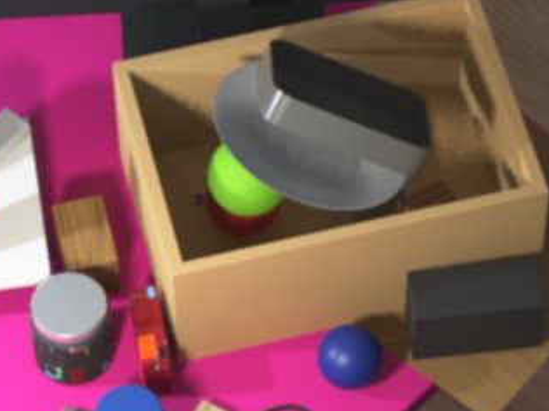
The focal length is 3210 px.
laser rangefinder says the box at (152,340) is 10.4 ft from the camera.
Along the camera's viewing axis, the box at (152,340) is 10.4 ft out.
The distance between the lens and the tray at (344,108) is 10.5 ft.
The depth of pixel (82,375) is 10.5 ft.
